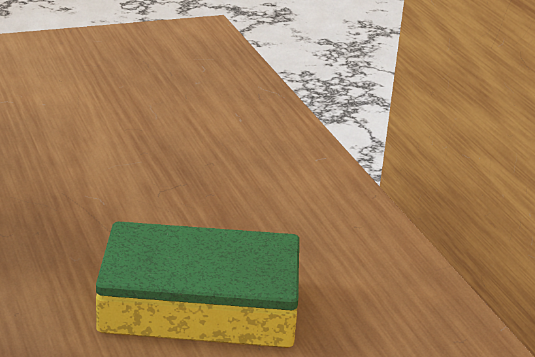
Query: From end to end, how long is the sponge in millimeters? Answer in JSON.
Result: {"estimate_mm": 88}
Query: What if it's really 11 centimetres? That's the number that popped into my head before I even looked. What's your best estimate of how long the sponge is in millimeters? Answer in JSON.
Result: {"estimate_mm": 88}
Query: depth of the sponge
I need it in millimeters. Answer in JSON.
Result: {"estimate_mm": 538}
